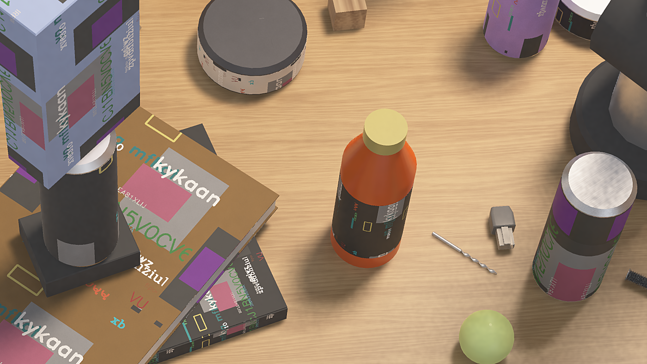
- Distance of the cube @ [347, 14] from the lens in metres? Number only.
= 1.6
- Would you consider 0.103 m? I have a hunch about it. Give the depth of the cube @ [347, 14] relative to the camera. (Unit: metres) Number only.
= 1.6
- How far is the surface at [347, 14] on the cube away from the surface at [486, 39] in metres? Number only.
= 0.114
